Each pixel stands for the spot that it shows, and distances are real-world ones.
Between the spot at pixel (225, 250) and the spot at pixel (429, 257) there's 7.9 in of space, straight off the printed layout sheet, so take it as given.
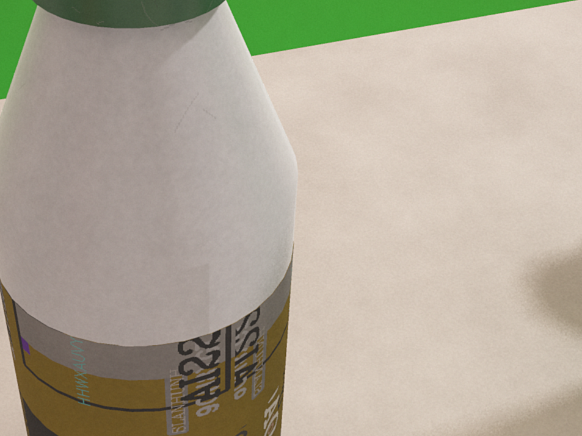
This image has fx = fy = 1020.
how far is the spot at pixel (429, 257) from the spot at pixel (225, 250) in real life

7.9 in.

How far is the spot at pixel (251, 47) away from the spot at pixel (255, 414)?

Approximately 65.4 in.

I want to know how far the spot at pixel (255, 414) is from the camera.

Approximately 8.4 in.

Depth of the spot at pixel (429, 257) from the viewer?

Approximately 14.5 in.

